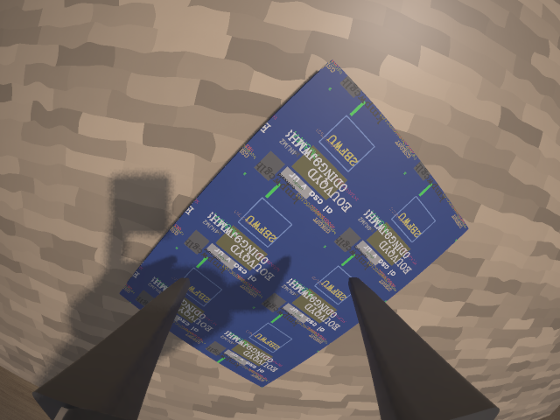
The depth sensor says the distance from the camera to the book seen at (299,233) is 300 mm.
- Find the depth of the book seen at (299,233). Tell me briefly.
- Seen from the camera, the book seen at (299,233) lies at a depth of 300 mm.
